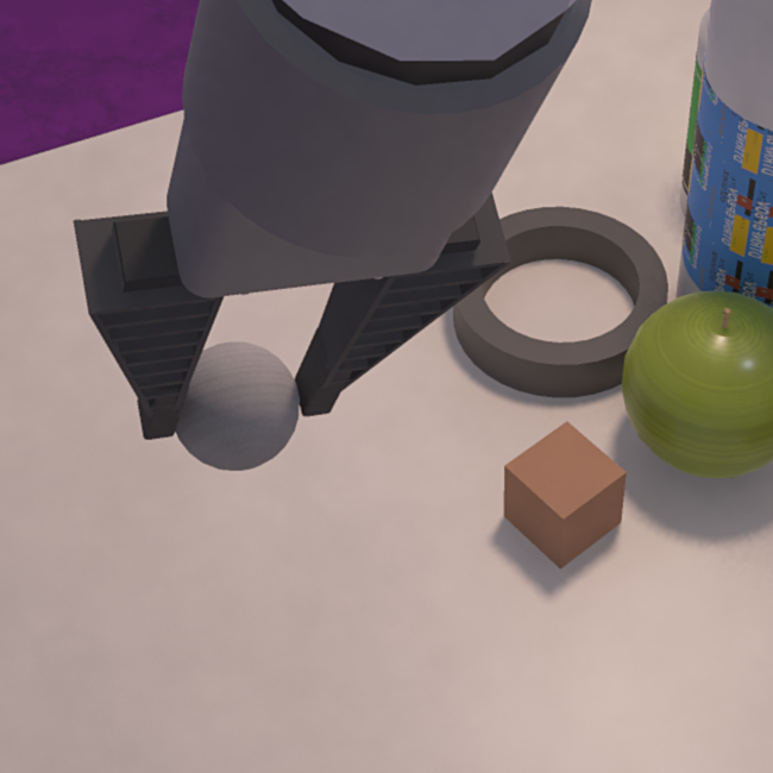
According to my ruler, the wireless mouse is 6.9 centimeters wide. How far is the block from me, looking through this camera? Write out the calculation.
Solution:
Actual span ≈ 5.2 cm
Edge pixels: (518, 528), (609, 458)
Apparent span = √((609 - 518)² + (528 - 458)²) = 115 px
Focal length ≈ 1790 px
Depth = focal length · actual span / apparent span = 1790 · 5.2 / 115 = 80.9 cm
